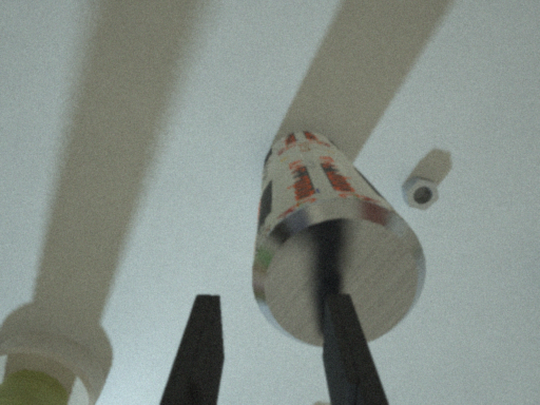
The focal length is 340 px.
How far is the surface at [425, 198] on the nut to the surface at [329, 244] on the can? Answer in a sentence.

Measured in 3D, the distance from the surface at [425, 198] on the nut to the surface at [329, 244] on the can is 158 mm.

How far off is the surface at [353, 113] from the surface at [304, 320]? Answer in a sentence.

From the surface at [304, 320] to the surface at [353, 113] it is 148 mm.

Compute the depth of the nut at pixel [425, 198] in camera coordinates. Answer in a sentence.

The distance between the lens and the nut at pixel [425, 198] is 227 mm.

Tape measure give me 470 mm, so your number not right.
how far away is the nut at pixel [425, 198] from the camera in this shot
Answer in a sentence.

The distance from the camera to the nut at pixel [425, 198] is 470 mm.

